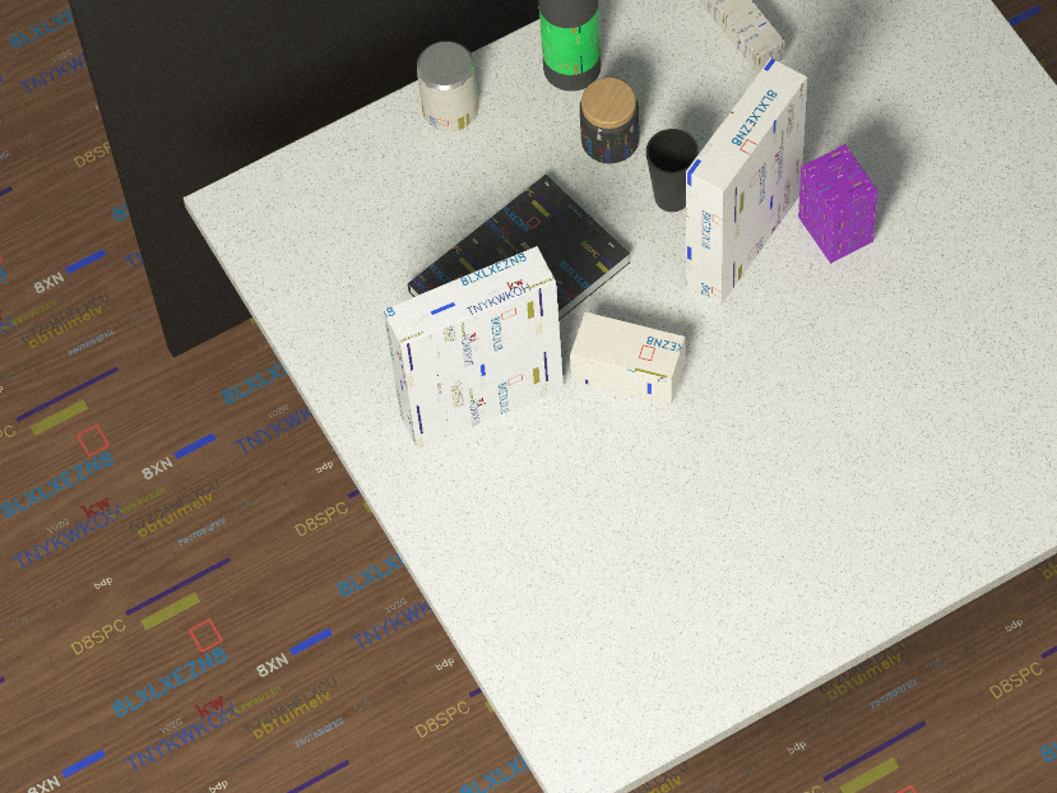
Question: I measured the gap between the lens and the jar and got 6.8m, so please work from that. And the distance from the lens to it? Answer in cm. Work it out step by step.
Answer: Distance = 680.0 cm (given)
Answer: 680.0 cm
